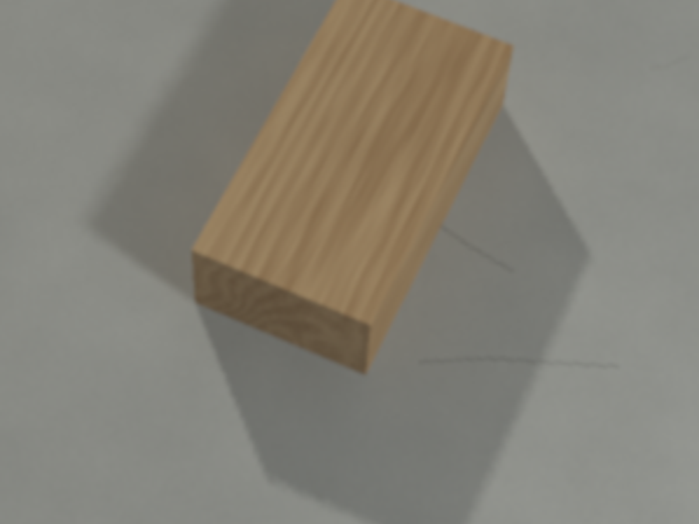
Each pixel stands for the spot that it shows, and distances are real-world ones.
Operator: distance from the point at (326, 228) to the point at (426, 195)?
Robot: Around 1.9 cm
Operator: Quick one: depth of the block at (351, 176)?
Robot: Around 35.9 cm
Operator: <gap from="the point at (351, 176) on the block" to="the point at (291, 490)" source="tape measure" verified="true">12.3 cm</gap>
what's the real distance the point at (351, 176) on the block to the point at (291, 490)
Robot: 12.3 cm
